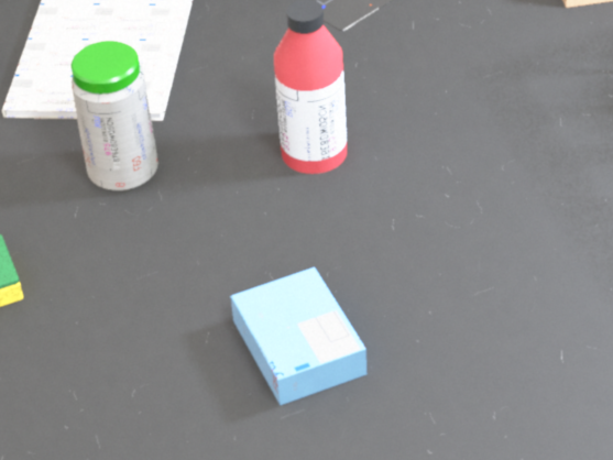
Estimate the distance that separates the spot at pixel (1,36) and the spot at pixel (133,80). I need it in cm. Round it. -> In the real scene, the spot at pixel (1,36) and the spot at pixel (133,80) are separated by 30 centimeters, point to point.
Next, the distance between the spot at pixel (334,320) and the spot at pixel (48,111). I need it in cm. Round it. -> Going straight from the spot at pixel (334,320) to the spot at pixel (48,111) covers 39 centimeters.
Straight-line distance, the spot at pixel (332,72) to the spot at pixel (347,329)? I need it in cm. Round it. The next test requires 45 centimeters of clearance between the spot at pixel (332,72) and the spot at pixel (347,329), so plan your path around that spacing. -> Between the spot at pixel (332,72) and the spot at pixel (347,329), the distance is 23 centimeters.
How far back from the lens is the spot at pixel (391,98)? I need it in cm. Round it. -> The distance from the camera to the spot at pixel (391,98) is 150 centimeters.
